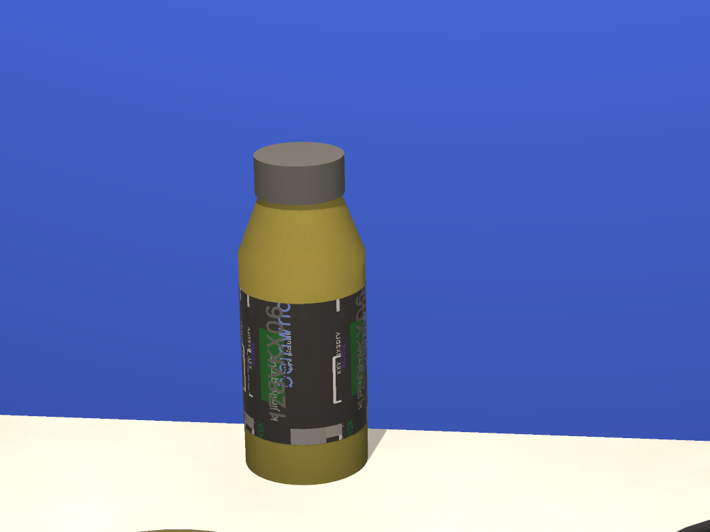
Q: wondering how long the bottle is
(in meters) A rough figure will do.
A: It's 0.12 m long.
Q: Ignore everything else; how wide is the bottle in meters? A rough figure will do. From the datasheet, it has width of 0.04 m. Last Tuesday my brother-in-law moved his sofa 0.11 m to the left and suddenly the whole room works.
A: It's 0.04 m, as stated.
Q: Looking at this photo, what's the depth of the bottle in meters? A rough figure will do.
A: Depth: 0.55 m.
